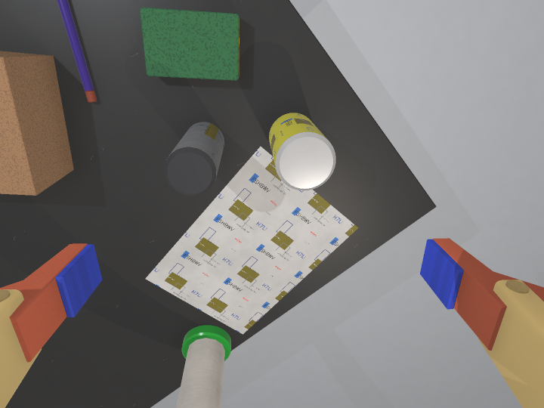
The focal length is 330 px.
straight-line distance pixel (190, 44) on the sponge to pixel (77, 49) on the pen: 0.14 meters
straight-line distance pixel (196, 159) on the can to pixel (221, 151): 0.07 meters
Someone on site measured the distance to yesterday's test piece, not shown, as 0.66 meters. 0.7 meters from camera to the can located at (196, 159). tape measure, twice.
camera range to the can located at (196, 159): 0.7 meters
